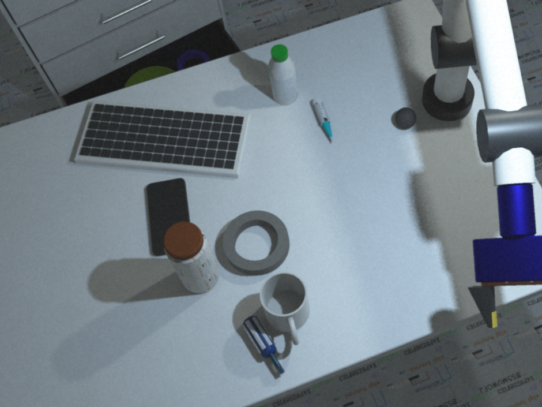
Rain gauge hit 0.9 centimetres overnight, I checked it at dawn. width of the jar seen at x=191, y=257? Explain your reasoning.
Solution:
Depth ≈ 114.0 cm
Edges: (173, 266), (210, 248)
Apparent size = √((210 − 173)² + (266 − 248)²) = 41 px
Focal length ≈ 750 px
Actual size = depth × apparent size / focal length = 114.0 × 41 / 750 = 6.2 cm
